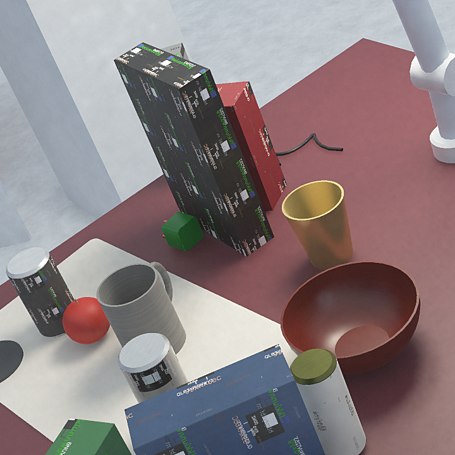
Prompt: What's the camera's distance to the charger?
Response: 163.9 cm.

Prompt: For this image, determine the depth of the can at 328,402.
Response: 117.3 cm.

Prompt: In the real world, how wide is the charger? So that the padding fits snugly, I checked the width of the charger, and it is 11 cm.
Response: 11 cm.

